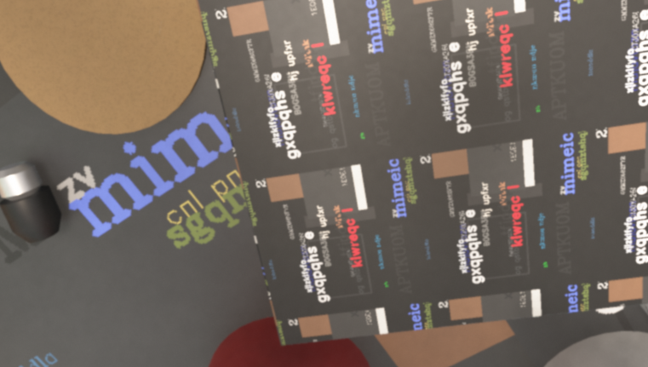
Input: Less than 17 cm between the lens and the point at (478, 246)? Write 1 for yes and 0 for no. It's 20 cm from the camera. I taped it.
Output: 0
